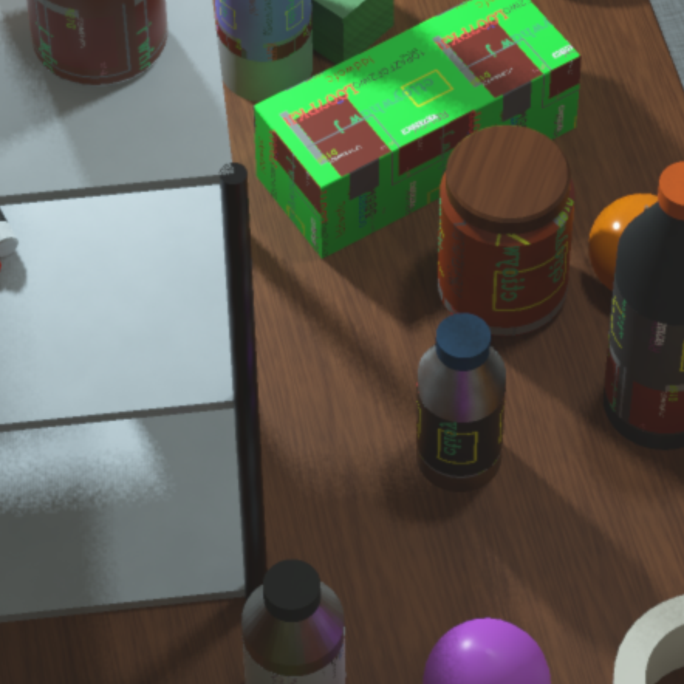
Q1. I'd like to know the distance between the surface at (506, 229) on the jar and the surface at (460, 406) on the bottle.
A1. The 3D distance between the surface at (506, 229) on the jar and the surface at (460, 406) on the bottle comes to 11 centimetres.

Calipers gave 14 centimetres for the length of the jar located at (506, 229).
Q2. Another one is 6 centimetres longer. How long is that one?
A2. Going by the figure you gave, it's 20 centimetres.

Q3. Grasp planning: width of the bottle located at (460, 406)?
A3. Measured across, the bottle located at (460, 406) comes to 5 centimetres.

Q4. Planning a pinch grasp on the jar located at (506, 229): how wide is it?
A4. The jar located at (506, 229) has a width of 8 centimetres.

